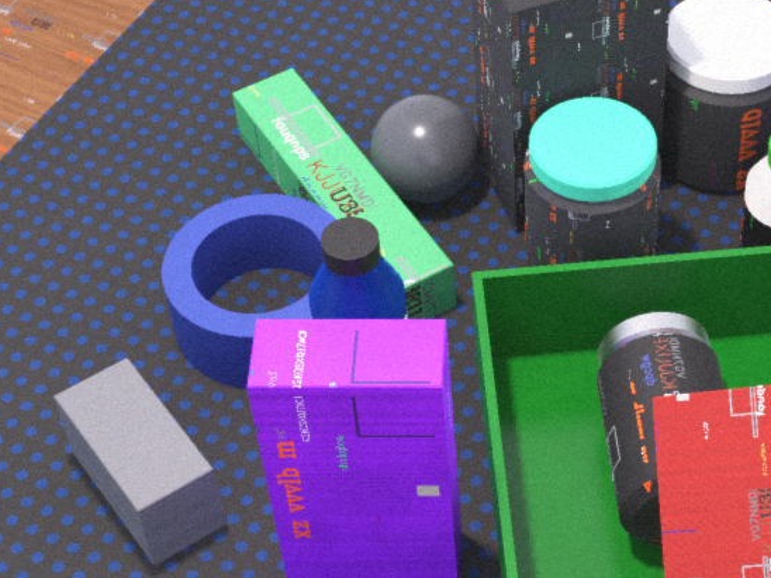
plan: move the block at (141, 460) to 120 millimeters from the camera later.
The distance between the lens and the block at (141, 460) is 985 millimeters.
